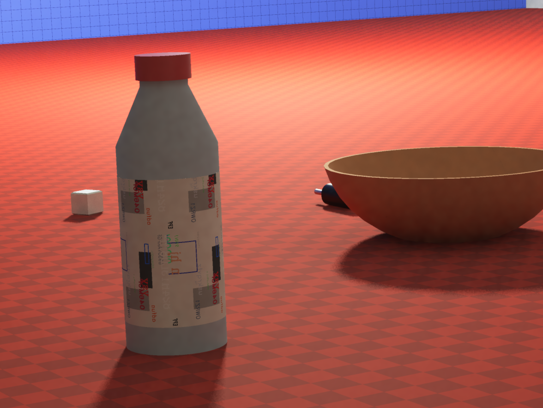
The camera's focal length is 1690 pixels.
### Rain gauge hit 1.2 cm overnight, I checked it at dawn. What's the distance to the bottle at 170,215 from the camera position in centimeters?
about 88 cm

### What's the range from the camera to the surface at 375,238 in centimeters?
about 121.7 cm

